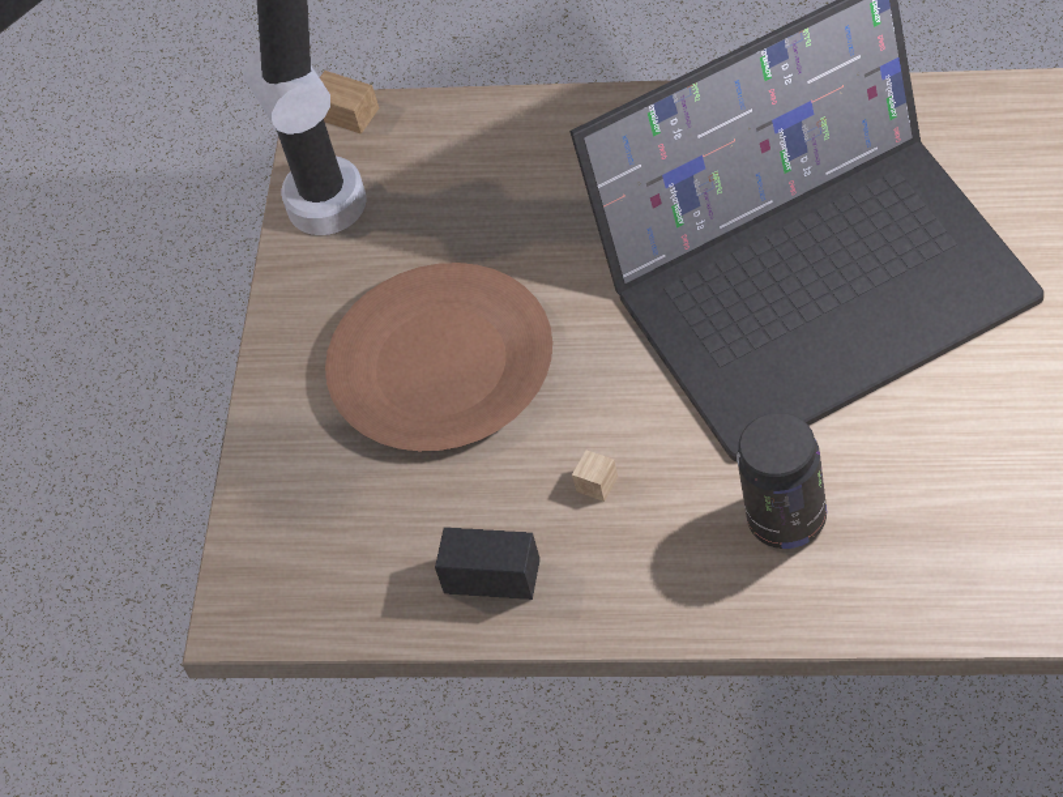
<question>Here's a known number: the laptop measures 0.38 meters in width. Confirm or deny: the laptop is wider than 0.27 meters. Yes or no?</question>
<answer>yes</answer>
